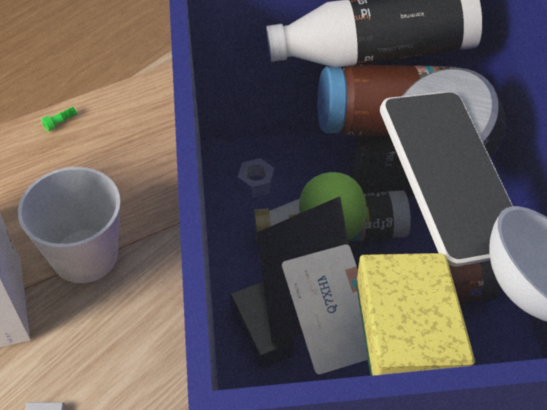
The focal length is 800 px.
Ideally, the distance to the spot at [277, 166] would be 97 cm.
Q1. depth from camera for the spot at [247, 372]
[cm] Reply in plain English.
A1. The range from the camera to the spot at [247, 372] is 66.5 cm.

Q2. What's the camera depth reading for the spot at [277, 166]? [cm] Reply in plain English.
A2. The depth at the spot at [277, 166] is 80.1 cm.

